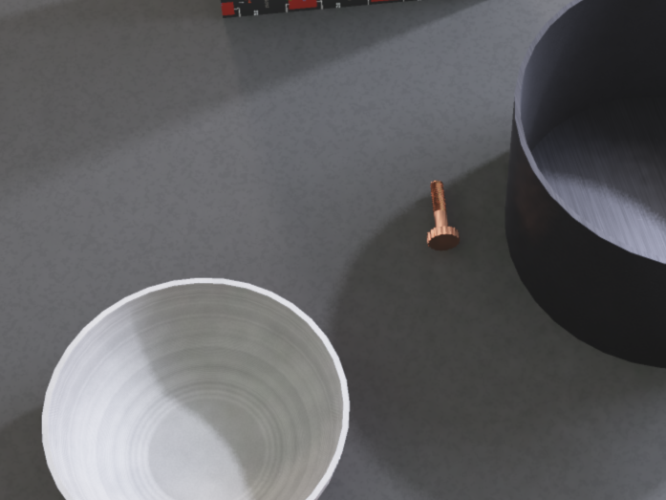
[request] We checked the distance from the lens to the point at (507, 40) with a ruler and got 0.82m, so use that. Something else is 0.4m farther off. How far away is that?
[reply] That would be 1.22m.
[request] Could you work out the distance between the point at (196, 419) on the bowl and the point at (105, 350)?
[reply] The 3D distance between the point at (196, 419) on the bowl and the point at (105, 350) comes to 0.053m.
